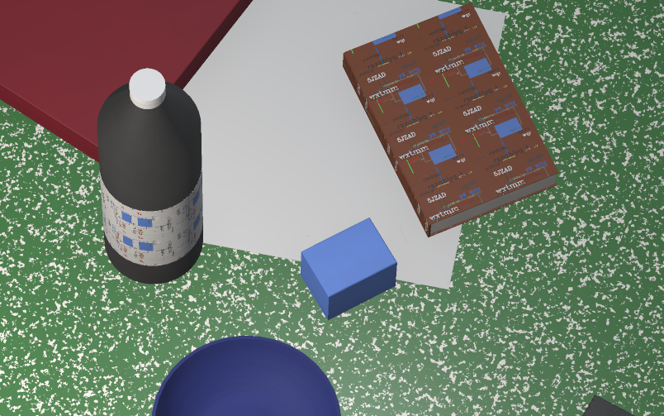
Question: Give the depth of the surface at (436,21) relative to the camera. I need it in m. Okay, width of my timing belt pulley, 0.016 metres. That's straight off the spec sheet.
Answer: 4.21 metres.

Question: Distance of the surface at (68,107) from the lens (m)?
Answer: 4.16 metres.

